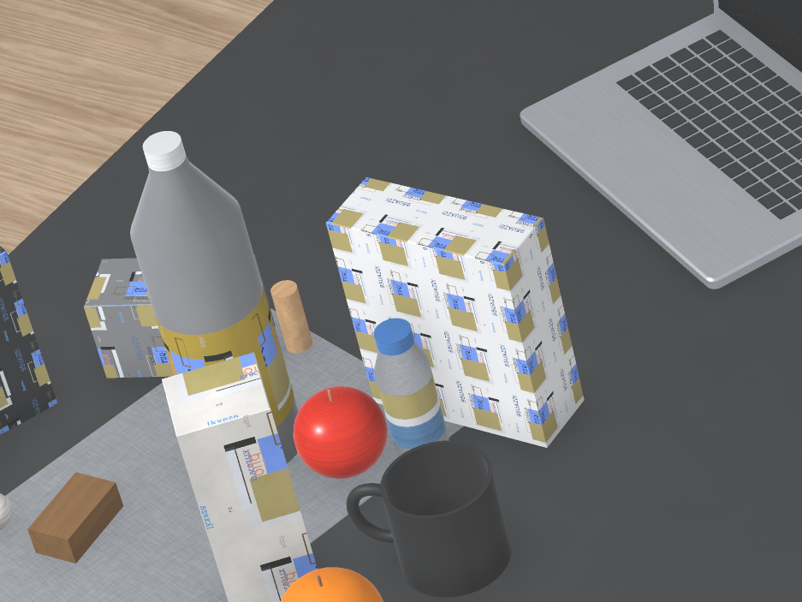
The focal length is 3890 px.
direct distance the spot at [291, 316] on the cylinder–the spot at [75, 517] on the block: 0.26 meters.
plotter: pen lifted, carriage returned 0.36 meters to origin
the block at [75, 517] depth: 3.09 meters.
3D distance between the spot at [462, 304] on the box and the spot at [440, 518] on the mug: 0.19 meters.
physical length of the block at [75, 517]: 0.08 meters.
